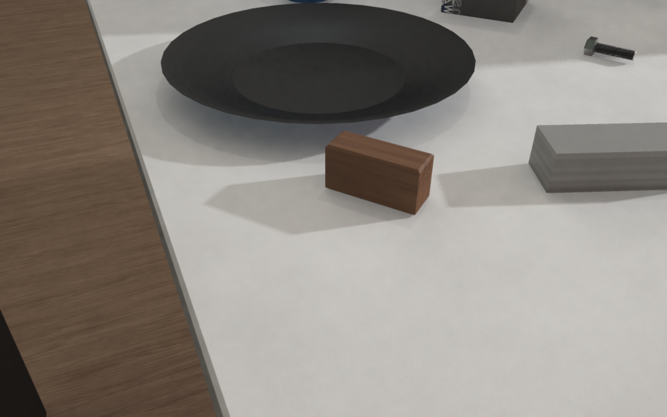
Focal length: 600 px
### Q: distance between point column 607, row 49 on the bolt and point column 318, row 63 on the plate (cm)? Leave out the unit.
21.9

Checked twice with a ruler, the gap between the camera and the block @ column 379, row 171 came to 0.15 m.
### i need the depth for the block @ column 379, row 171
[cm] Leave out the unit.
15

